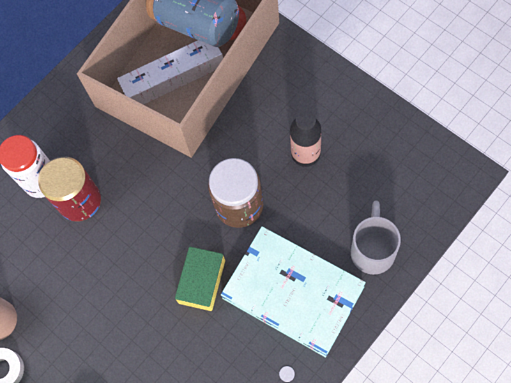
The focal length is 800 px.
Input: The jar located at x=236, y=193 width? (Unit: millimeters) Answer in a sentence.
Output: The jar located at x=236, y=193 measures 77mm across.
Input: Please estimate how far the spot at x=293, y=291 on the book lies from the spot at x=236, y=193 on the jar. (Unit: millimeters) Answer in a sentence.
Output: In the real scene, the spot at x=293, y=291 on the book and the spot at x=236, y=193 on the jar are separated by 179mm, point to point.
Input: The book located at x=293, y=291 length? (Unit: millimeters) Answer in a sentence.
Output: The span of the book located at x=293, y=291 along its longest direction is 186mm.
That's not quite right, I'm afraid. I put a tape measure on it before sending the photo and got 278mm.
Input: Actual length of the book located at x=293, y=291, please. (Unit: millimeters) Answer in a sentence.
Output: The span of the book located at x=293, y=291 along its longest direction is 278mm.
